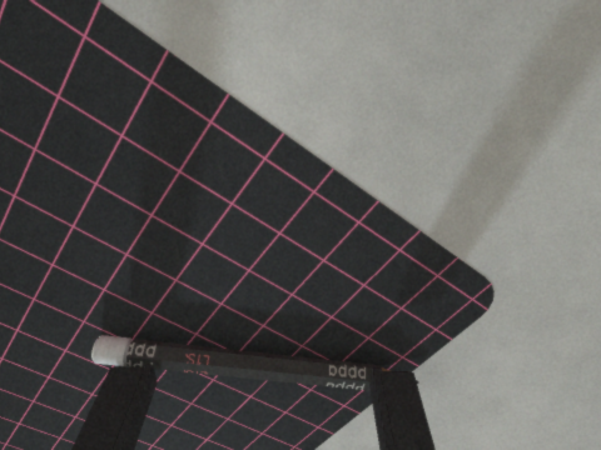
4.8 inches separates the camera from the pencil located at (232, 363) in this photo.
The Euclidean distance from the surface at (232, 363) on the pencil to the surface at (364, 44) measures 3.8 inches.
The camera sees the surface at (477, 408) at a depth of 5.8 inches.
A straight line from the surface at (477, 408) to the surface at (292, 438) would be 2.8 inches long.
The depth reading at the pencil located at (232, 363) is 4.8 inches.
